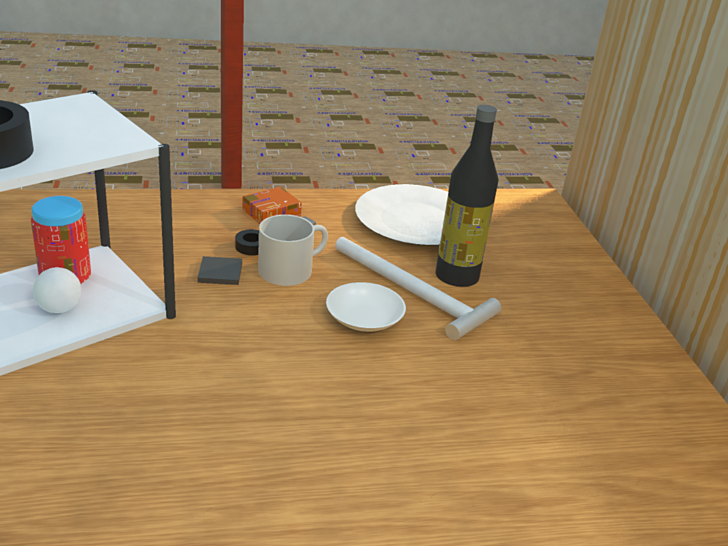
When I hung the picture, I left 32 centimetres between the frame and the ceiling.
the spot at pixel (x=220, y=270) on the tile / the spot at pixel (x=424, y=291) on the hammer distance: 33.4 centimetres
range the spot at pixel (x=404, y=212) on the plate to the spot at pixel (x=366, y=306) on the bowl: 33.4 centimetres
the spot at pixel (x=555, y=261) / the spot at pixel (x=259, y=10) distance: 350.5 centimetres
